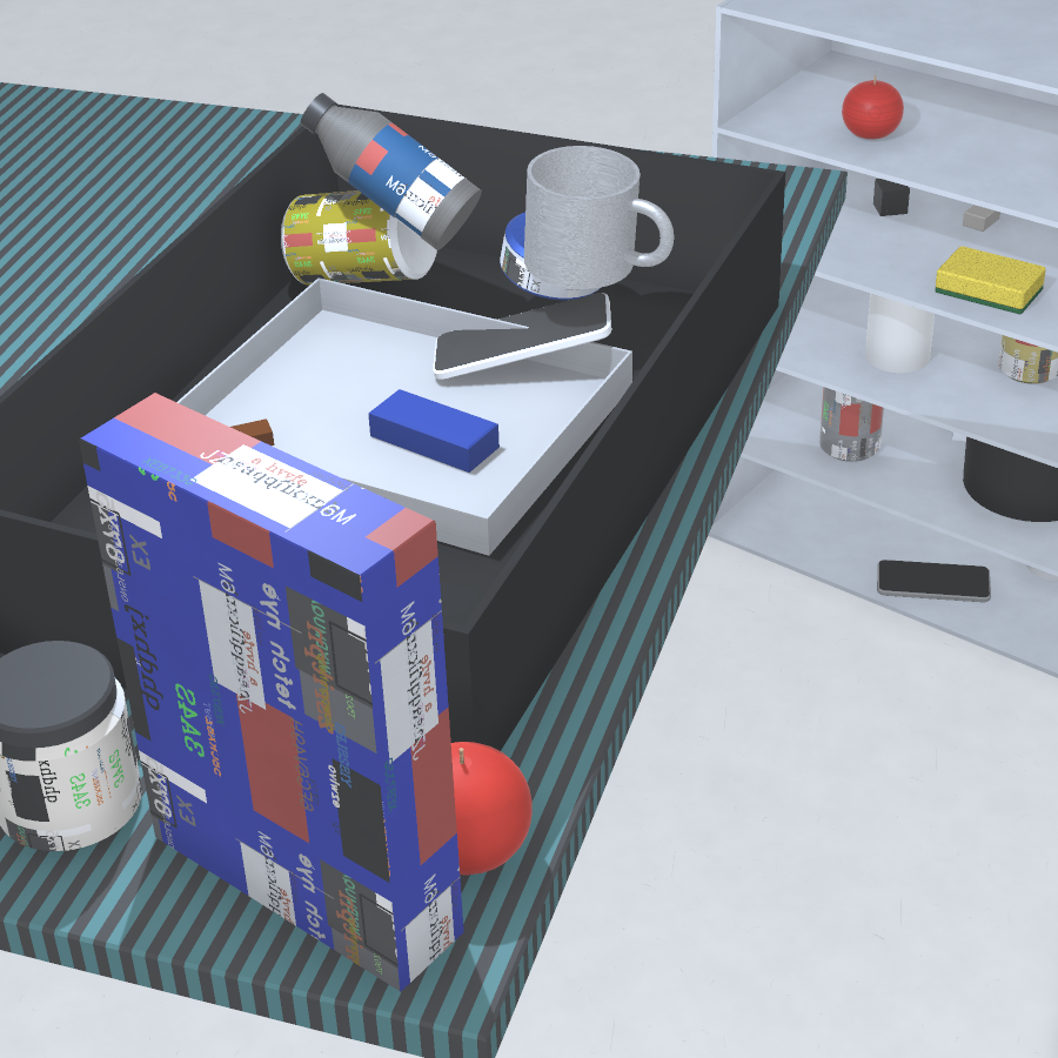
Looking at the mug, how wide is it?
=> About 0.1 m across.
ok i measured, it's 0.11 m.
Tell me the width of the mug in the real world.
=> 0.11 m wide.
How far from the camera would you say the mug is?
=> 1.57 m.
